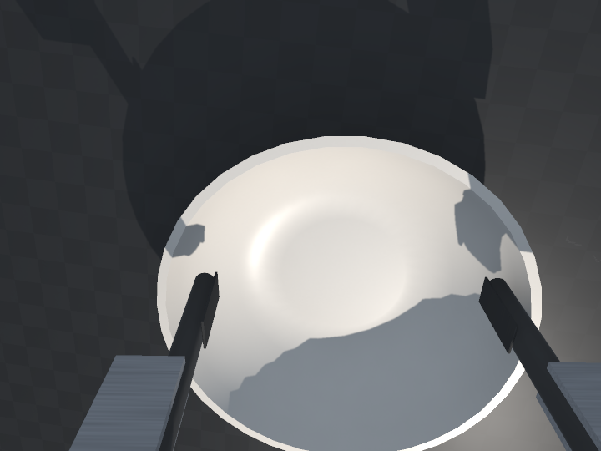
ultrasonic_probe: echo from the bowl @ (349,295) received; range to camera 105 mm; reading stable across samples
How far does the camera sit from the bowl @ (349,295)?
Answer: 105 mm
